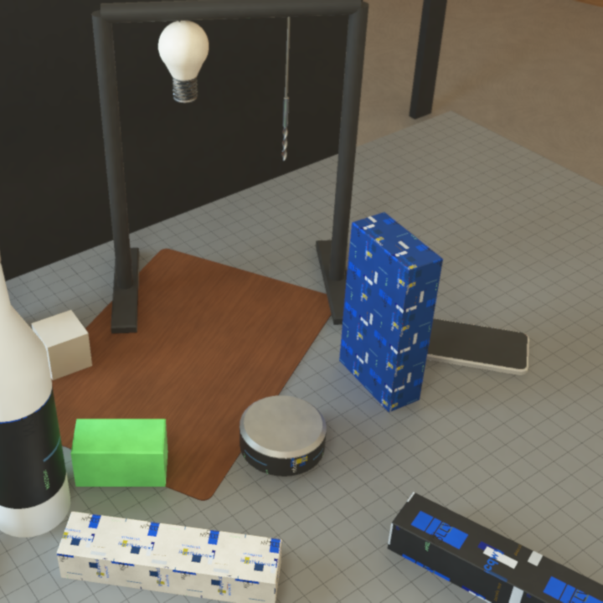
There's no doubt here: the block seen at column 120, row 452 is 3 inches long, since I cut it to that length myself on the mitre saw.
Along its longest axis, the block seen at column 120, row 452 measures 3 inches.
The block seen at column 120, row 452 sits 29.6 inches from the camera.
